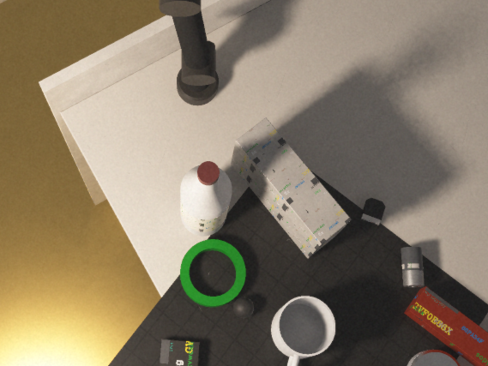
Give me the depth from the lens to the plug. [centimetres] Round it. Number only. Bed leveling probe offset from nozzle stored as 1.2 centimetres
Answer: 153
